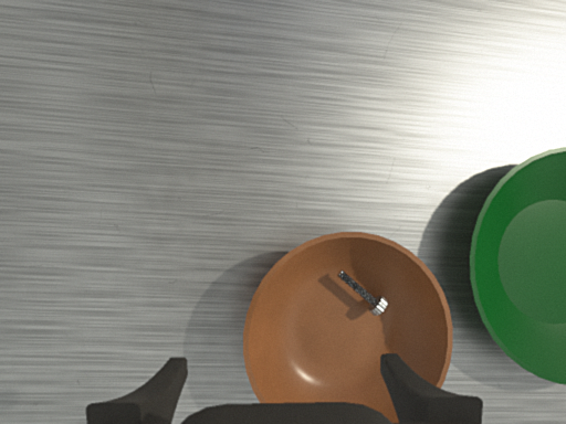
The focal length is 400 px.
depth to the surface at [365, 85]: 255 mm
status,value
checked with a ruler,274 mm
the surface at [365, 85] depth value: 274 mm
